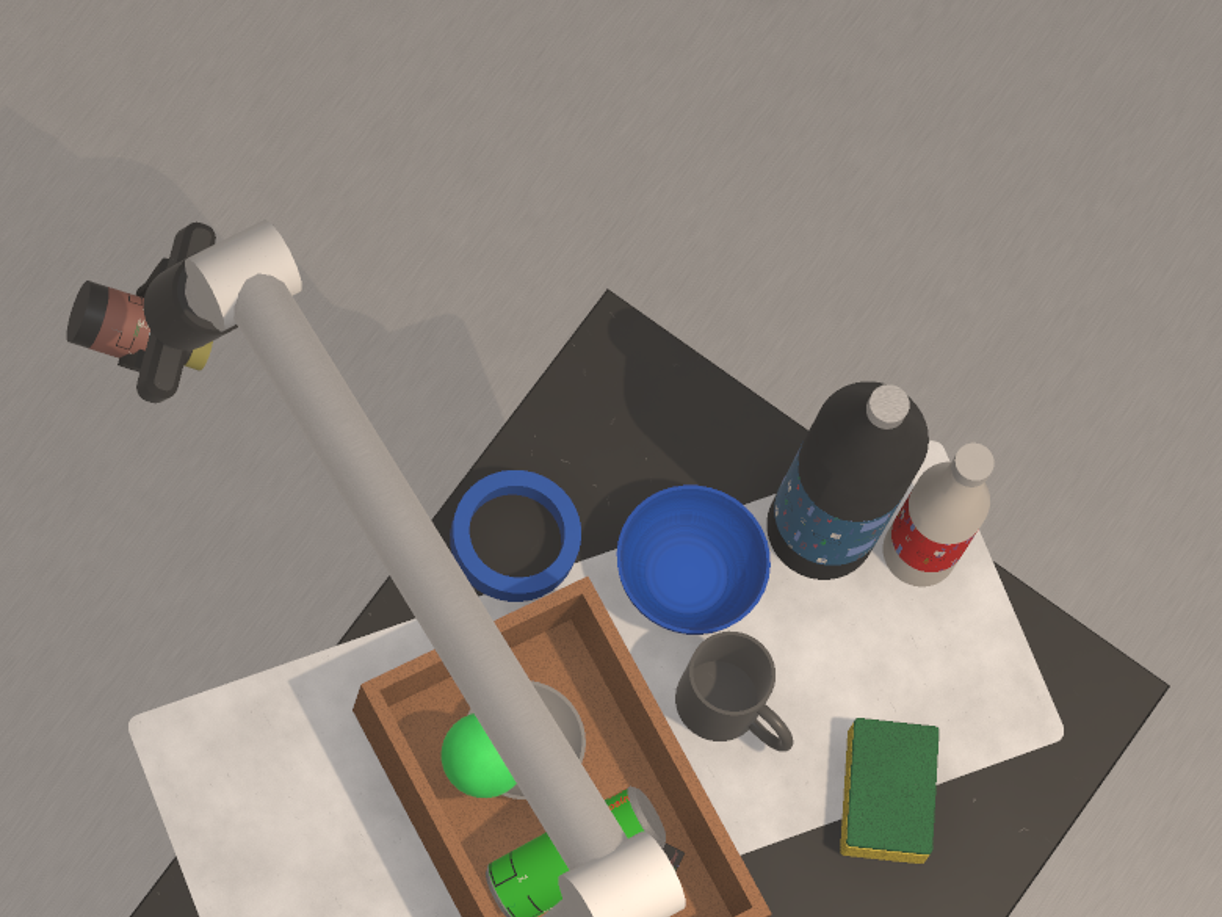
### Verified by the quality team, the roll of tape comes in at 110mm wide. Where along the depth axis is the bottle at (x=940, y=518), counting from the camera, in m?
4.98 metres

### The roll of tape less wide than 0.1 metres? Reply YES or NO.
NO

